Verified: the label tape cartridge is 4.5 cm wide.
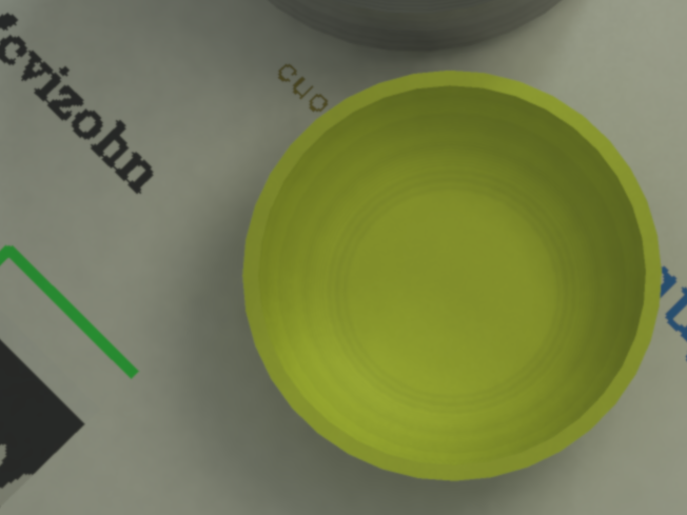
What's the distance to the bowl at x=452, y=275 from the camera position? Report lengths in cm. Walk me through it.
True size ≈ 7.9 cm
Endpoints: (306, 421), (598, 129)
Apparent size = √((598 - 306)² + (421 - 129)²) = 413 px
Focal length ≈ 3350 px
Depth = focal length · true size / apparent size = 3350 · 7.9 / 413 = 64.1 cm
